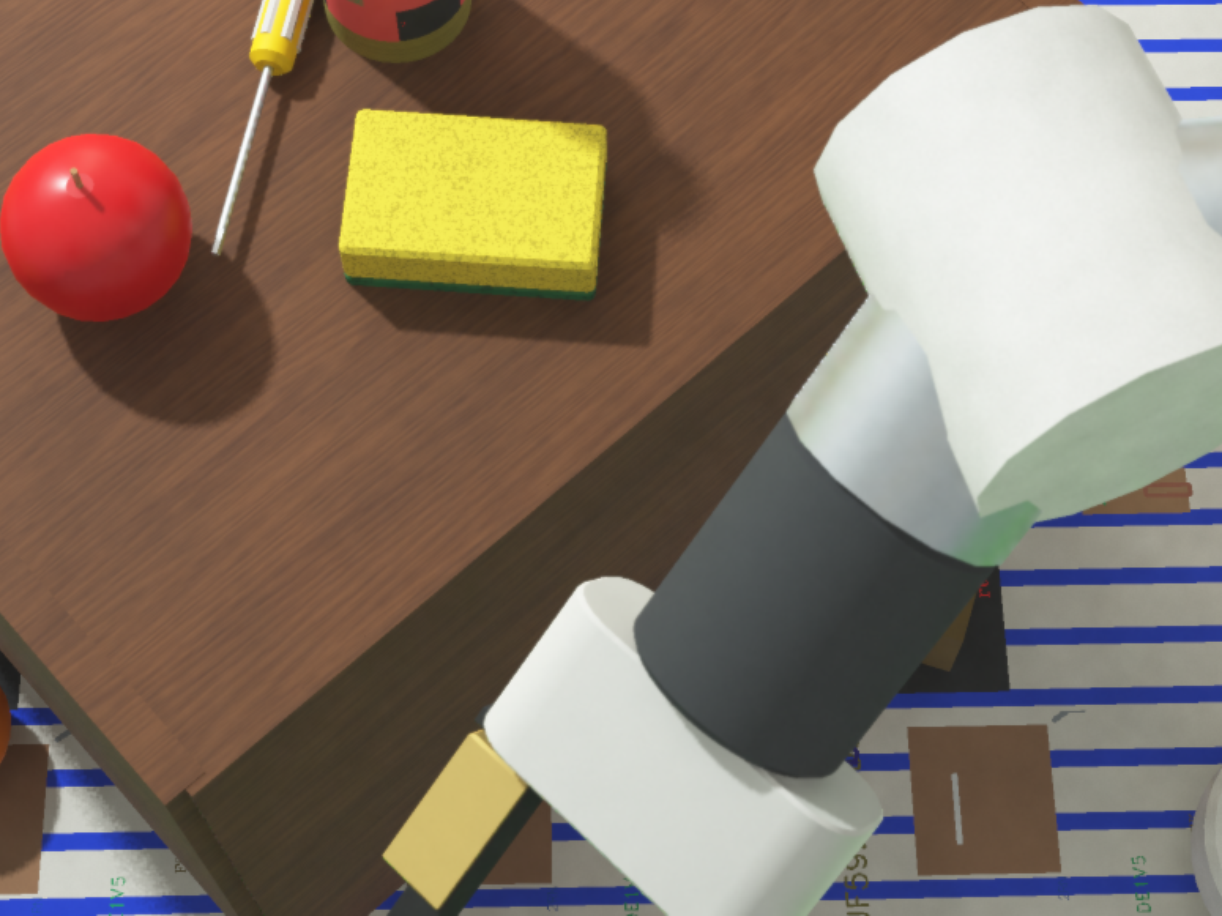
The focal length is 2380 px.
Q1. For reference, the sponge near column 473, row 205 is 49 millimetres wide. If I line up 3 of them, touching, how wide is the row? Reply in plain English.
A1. That comes to 147 millimetres.

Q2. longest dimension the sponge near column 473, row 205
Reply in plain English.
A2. Along its longest axis, the sponge near column 473, row 205 measures 70 millimetres.

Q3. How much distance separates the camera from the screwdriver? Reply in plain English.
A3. The screwdriver has a depth from the camera of 683 millimetres.

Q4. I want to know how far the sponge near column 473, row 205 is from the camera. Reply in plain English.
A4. Relative to the camera, the sponge near column 473, row 205 sits at a depth of 653 millimetres.

